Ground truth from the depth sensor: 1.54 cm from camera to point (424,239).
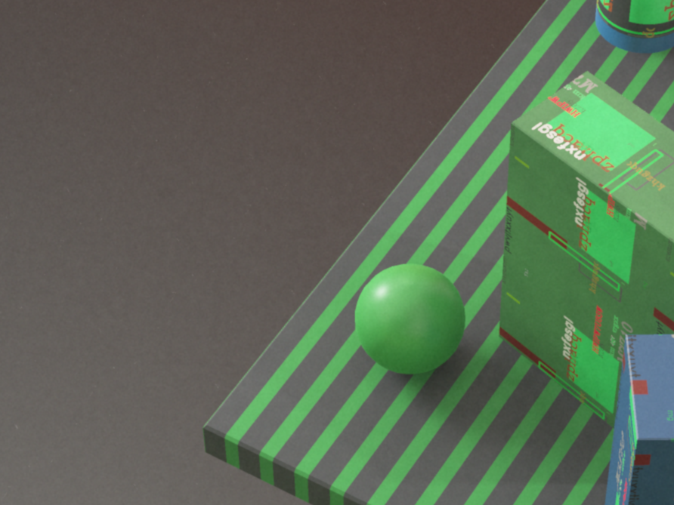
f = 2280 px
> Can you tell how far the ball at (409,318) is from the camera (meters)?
1.41 metres
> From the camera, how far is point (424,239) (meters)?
1.54 cm can't be right. It looks like about 1.54 metres.
